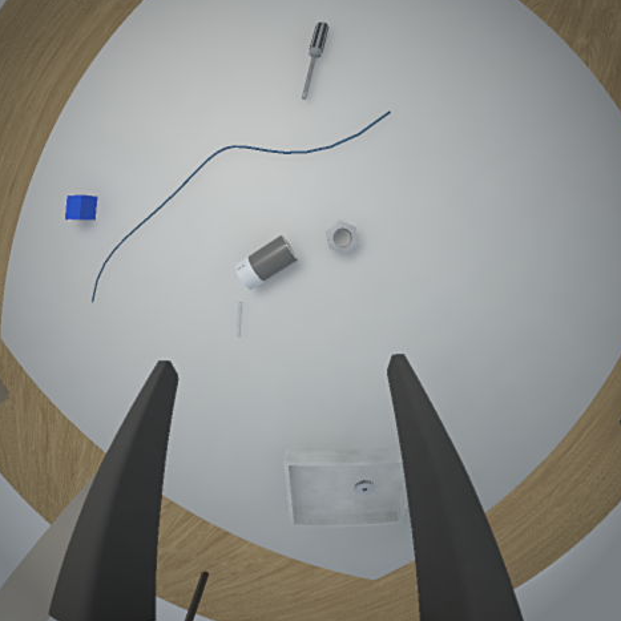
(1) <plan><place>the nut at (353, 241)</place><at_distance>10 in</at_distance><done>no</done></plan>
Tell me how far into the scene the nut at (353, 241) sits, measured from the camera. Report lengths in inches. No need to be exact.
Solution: 12 in
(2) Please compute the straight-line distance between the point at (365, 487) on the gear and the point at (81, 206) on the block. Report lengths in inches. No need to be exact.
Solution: 23 in
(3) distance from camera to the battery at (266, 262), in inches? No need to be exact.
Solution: 11 in
